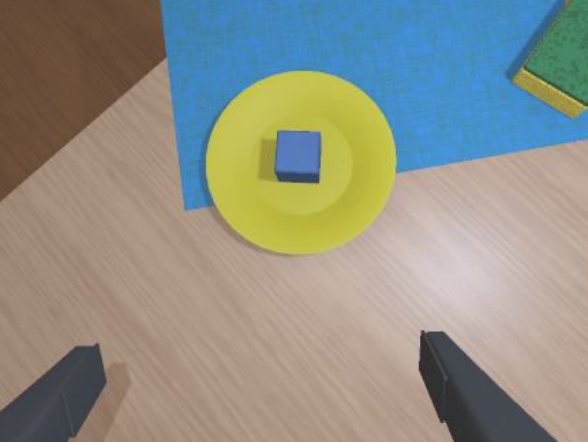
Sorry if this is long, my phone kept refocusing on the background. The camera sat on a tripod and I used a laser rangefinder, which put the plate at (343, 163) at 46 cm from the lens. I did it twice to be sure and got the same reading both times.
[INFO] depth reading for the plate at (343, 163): 46 cm
